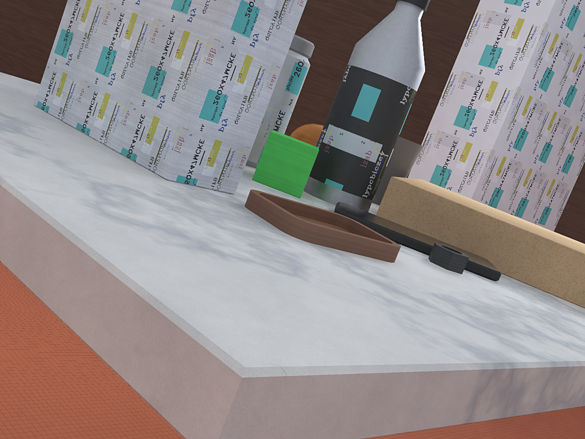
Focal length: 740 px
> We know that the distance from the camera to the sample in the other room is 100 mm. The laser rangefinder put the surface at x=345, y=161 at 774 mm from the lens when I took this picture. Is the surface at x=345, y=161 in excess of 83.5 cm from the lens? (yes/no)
No.
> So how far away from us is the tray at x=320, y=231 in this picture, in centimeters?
50.2 cm from the camera.
